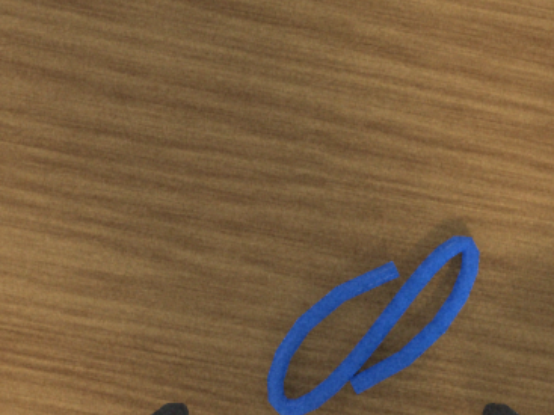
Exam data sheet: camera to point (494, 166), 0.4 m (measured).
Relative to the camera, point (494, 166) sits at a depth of 0.4 m.
